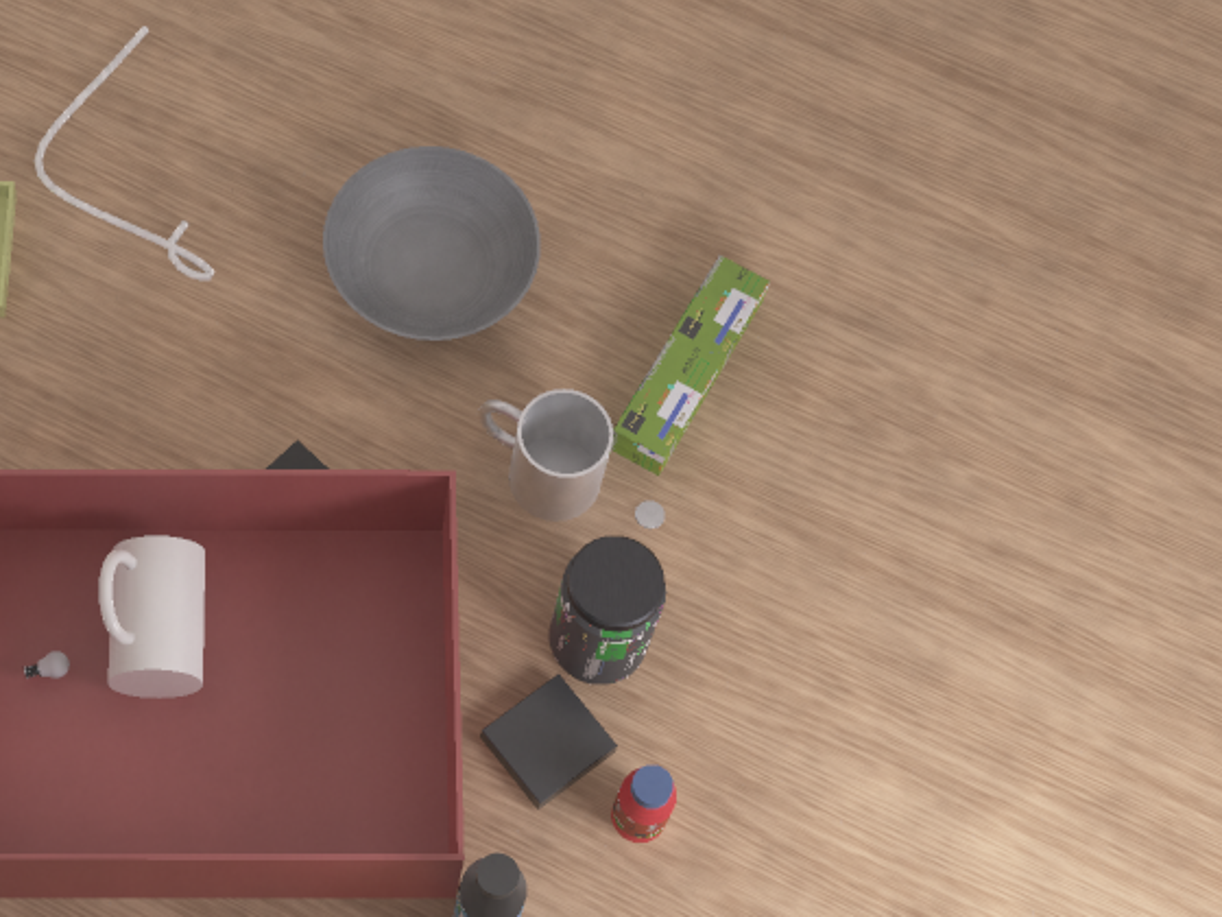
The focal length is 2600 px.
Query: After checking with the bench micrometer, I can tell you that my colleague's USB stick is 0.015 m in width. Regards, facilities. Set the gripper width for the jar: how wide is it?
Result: 0.08 m
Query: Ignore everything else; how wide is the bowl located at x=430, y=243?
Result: 0.18 m
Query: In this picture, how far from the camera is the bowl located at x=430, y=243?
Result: 2.19 m
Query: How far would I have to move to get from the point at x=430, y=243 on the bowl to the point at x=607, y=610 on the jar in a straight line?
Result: 0.41 m
